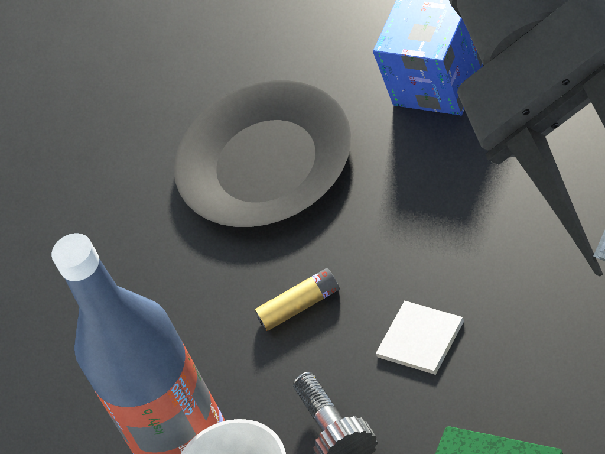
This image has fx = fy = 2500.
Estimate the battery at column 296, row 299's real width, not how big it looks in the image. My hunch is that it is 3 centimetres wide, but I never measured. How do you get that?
Distance ≈ 205.9 cm
Edge pixels: (290, 288), (302, 310)
Size in the image = √((302 - 290)² + (310 - 288)²) = 25 px
Physical size = distance × size in the image / focal length = 205.9 × 25 / 2500 = 2.1 cm
